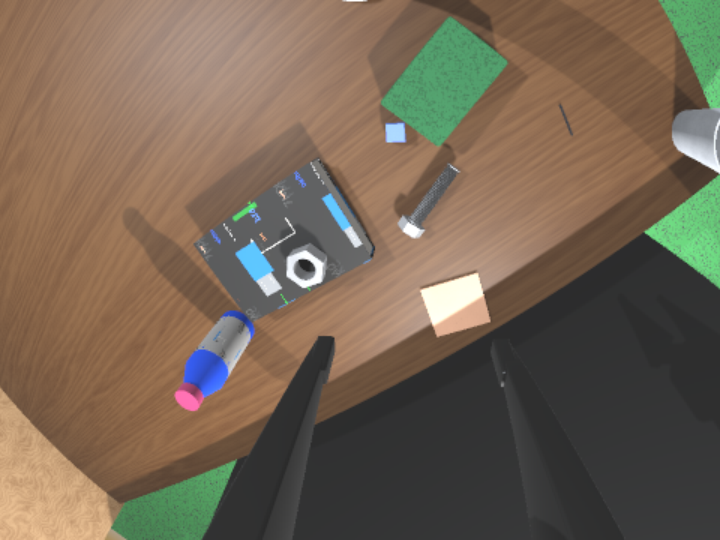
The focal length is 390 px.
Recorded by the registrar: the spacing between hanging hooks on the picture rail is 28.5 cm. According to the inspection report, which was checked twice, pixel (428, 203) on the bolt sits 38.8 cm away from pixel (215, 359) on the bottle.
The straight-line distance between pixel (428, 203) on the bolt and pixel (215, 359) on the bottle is 38.8 cm.
